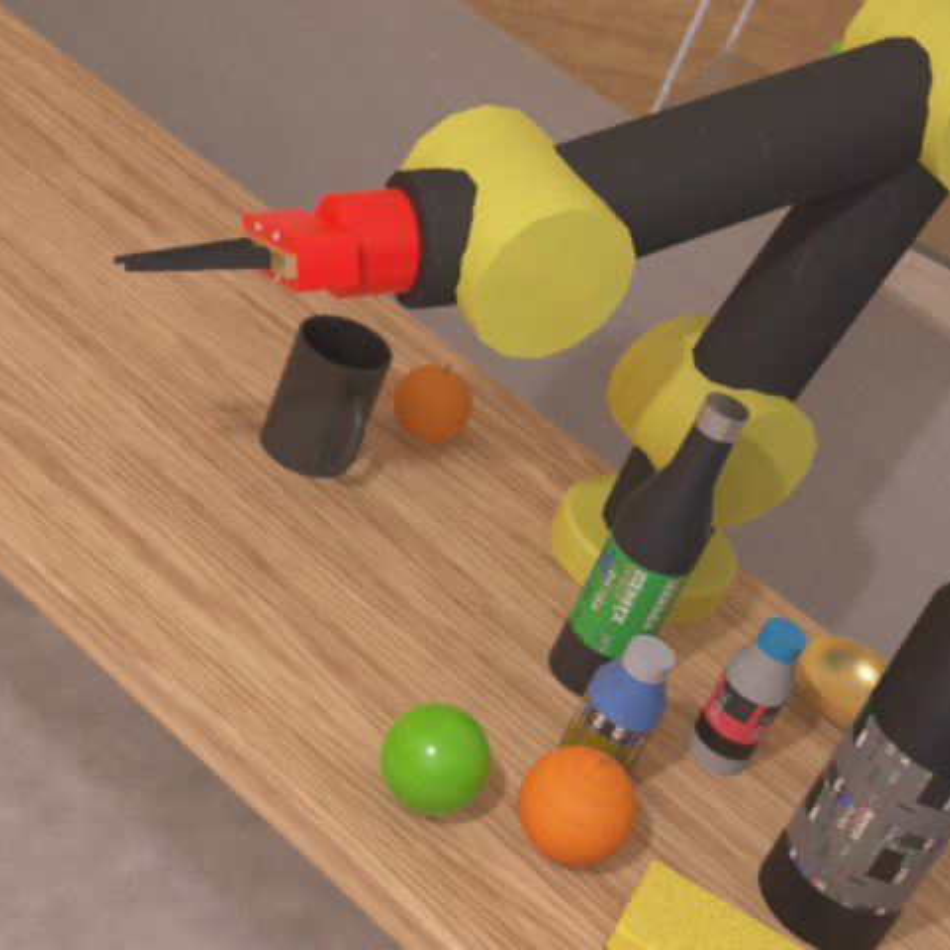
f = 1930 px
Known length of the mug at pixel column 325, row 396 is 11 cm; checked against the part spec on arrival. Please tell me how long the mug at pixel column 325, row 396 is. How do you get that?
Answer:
True size = 11.0 cm (from the question)
No estimate is needed, so the answer is 11.0 cm.
